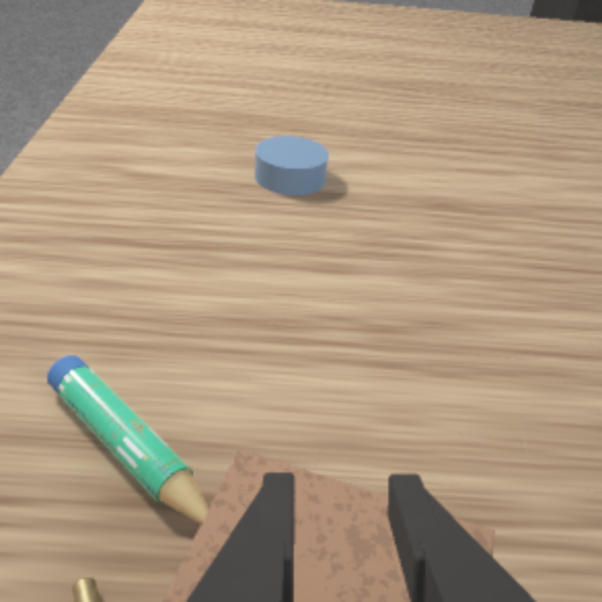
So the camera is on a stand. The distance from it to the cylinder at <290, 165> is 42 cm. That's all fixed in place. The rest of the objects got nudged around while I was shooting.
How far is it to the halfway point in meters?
0.21 m.
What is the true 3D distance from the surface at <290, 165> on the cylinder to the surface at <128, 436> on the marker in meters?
Approximately 0.235 m.
